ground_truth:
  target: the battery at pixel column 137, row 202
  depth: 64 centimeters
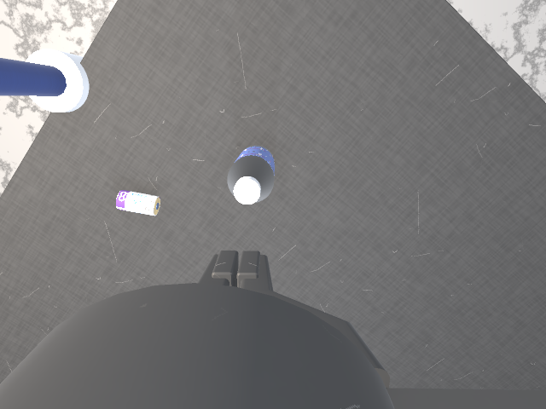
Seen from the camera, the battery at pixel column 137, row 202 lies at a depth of 64 centimeters.
